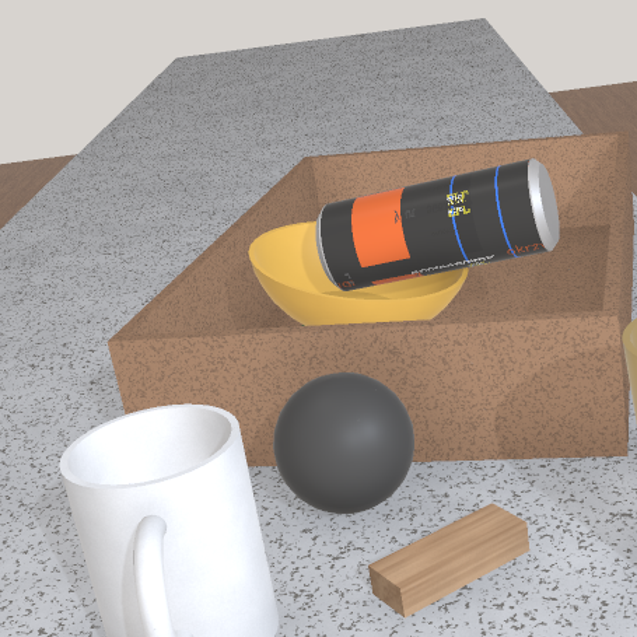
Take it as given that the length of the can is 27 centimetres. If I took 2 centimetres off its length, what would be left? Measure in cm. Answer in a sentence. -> It works out to 25 centimetres.
